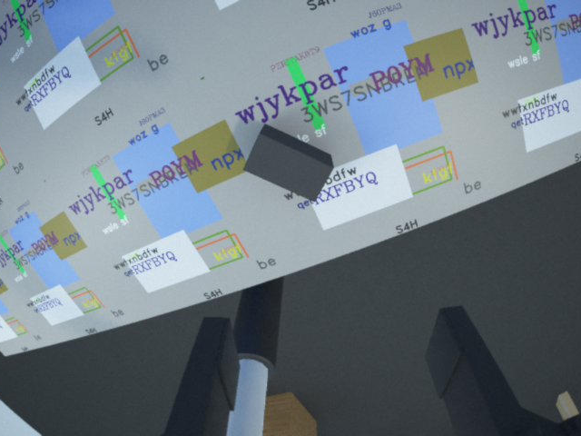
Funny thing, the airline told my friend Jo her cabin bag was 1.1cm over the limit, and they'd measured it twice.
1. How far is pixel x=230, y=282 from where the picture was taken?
Somewhere near 50.1cm.
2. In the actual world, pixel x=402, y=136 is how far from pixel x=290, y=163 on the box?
Straight line: 14.3cm.
